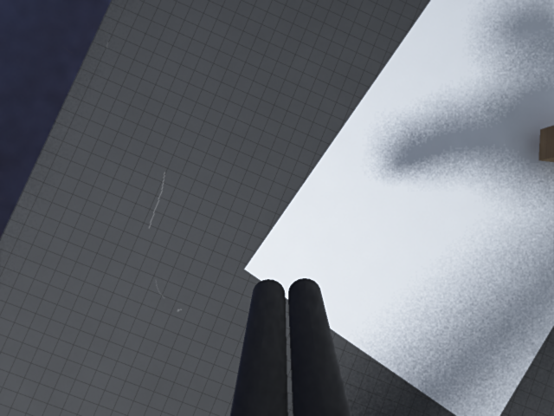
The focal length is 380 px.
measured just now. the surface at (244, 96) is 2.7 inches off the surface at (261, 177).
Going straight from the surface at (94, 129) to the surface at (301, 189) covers 6.8 inches.
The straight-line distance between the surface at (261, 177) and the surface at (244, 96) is 2.7 inches.
